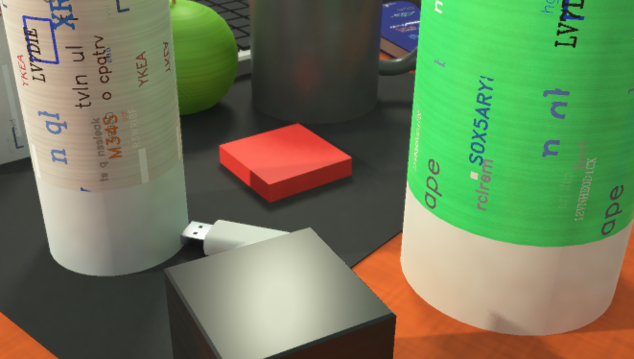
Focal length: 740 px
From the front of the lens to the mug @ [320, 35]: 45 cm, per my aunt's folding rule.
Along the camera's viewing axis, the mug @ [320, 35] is 45 cm out.
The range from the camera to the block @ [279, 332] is 22 cm.
